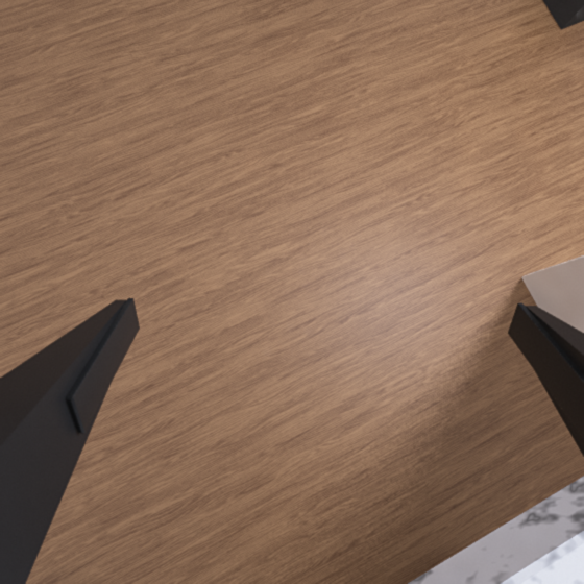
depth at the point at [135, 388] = 89 cm.
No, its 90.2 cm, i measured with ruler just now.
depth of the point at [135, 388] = 90.2 cm.
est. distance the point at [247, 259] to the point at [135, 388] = 36.8 cm.
